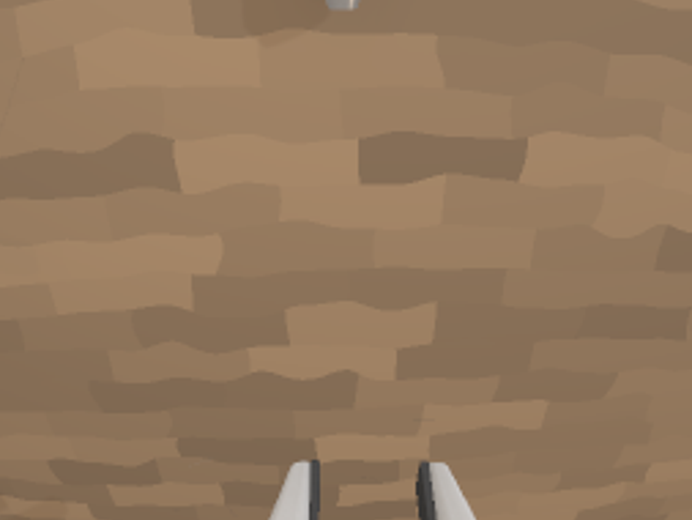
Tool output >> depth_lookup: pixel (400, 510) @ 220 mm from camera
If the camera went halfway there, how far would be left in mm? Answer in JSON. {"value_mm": 110}
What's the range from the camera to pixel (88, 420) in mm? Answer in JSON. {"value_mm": 189}
